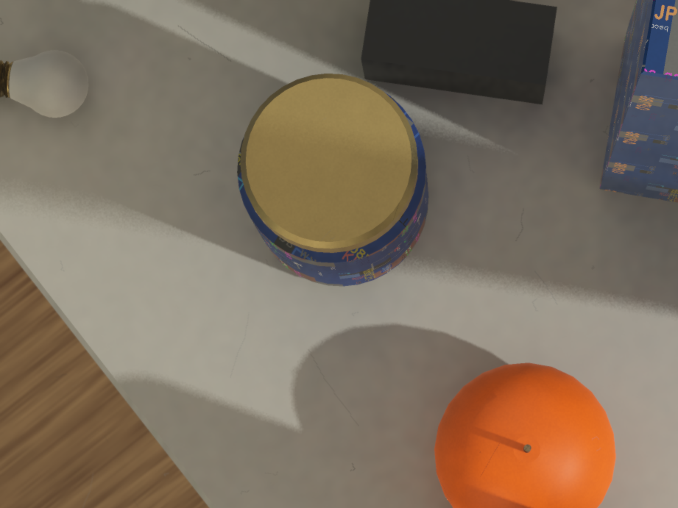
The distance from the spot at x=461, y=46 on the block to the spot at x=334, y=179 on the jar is 9 cm.
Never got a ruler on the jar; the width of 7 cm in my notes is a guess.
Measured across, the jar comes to 6 cm.
